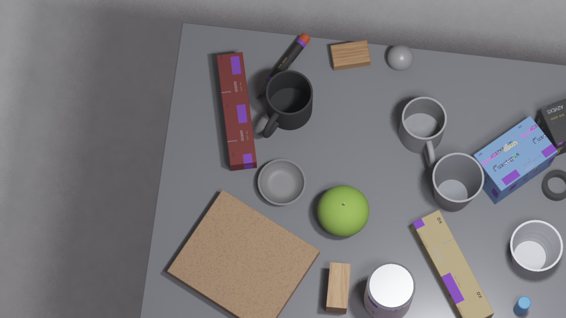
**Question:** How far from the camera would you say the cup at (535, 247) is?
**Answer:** roughly 2.68 meters

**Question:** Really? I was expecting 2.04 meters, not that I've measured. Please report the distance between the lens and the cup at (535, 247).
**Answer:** roughly 2.68 meters

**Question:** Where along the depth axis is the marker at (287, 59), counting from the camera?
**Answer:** roughly 2.75 meters

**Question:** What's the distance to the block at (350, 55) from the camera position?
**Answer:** roughly 2.75 meters

